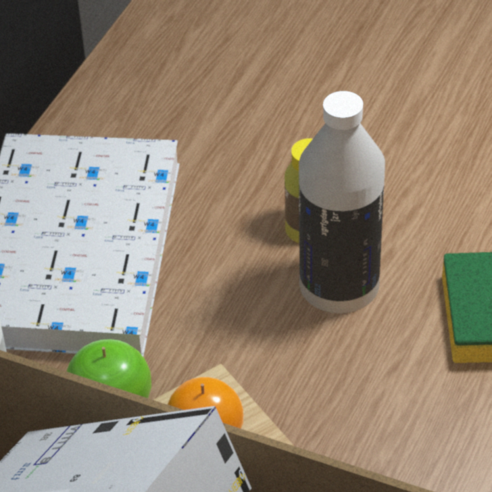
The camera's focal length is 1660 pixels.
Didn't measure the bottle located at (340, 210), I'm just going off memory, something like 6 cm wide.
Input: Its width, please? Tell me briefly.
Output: In reality, the bottle located at (340, 210) is 7 cm wide.
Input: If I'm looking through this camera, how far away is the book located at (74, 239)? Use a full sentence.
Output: Relative to the camera, the book located at (74, 239) sits at a depth of 146 cm.
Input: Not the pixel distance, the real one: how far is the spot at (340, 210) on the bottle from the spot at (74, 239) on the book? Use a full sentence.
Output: The Euclidean distance from the spot at (340, 210) on the bottle to the spot at (74, 239) on the book measures 25 cm.
